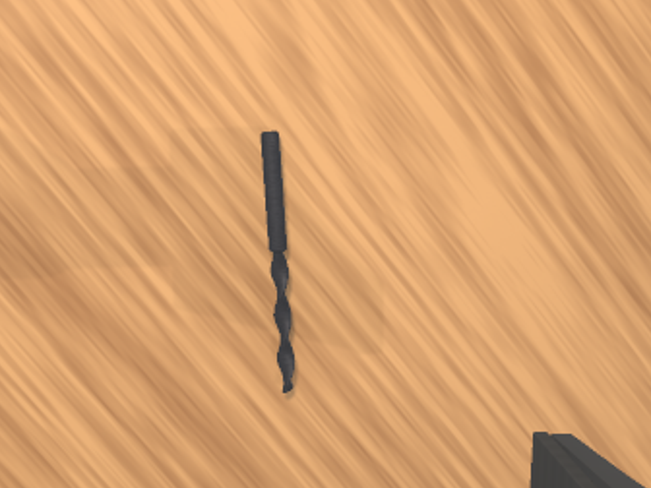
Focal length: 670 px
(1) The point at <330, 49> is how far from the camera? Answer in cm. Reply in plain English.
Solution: About 14.7 centimeters.
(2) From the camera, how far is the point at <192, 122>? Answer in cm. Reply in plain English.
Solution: It's roughly 14.5 centimeters from the lens.
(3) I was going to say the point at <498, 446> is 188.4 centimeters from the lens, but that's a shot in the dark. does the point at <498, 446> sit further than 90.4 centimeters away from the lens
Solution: No.
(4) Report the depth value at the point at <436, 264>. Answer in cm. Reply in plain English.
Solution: The depth is 16.4 centimeters.
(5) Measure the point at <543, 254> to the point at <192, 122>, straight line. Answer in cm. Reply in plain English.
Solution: Around 8.7 centimeters, point to point.
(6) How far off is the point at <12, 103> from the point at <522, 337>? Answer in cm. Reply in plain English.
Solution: Straight line: 13 centimeters.
